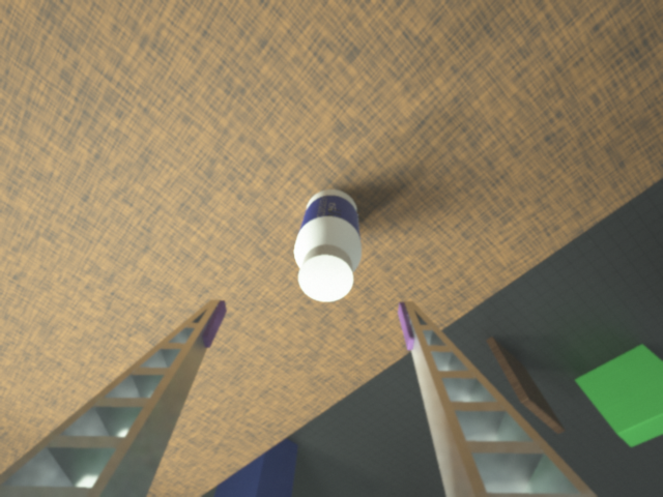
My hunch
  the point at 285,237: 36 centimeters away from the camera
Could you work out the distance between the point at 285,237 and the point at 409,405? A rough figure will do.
roughly 175 centimeters

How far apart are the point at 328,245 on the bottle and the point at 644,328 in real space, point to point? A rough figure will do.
roughly 194 centimeters

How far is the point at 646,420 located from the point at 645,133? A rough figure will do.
roughly 171 centimeters

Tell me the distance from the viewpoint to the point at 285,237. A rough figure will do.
roughly 28 centimeters

